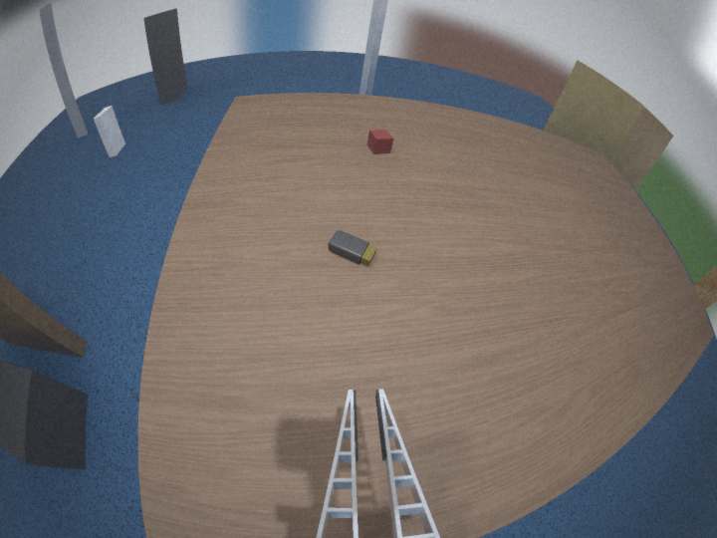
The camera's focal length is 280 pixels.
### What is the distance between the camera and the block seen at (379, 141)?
Roughly 444 millimetres.

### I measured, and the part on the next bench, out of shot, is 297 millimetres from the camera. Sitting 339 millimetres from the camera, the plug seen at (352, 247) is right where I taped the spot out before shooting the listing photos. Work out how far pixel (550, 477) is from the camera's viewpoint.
Roughly 211 millimetres.

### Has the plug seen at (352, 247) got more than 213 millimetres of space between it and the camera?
Yes.

